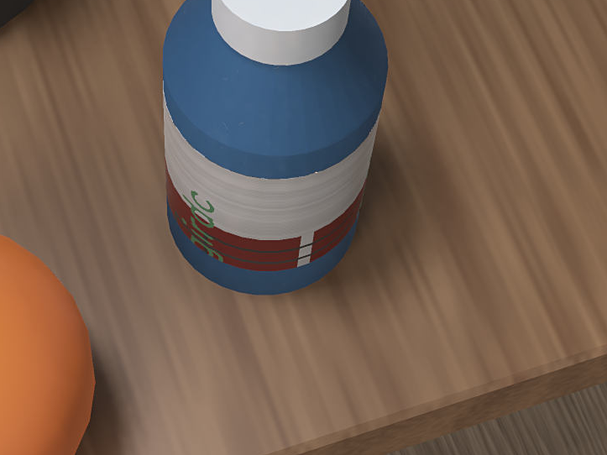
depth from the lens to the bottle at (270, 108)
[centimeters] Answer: 34.2 centimeters
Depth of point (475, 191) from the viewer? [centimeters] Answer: 43.3 centimeters
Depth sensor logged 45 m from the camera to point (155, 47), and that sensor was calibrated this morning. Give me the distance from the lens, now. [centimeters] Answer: About 44.8 centimeters, going by the photo. Is 45 m a typo?
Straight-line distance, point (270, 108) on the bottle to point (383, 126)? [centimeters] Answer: 10.3 centimeters
